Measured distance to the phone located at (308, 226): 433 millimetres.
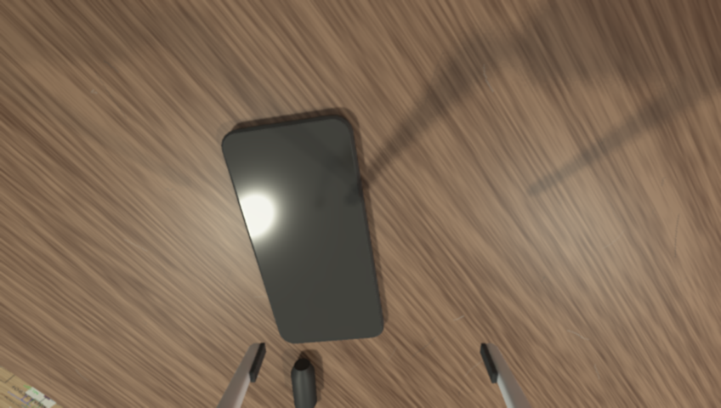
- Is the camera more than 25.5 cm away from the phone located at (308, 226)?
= yep
